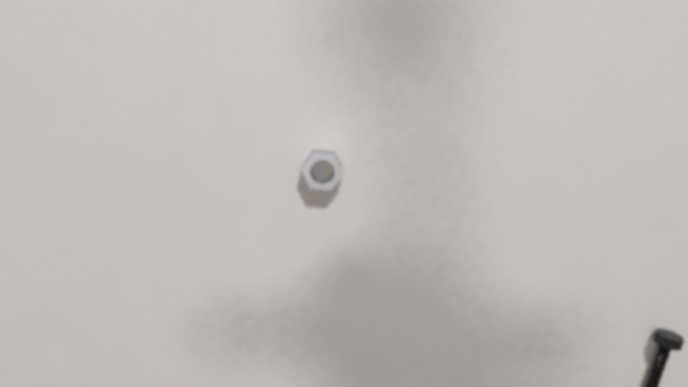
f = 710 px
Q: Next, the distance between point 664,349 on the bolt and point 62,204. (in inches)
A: 8.8 inches
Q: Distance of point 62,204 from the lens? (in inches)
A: 10 inches
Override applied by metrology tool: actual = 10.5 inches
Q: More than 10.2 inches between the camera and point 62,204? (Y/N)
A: Y
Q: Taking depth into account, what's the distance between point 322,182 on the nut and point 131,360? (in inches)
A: 4.2 inches
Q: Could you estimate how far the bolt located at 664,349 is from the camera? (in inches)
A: 11.1 inches
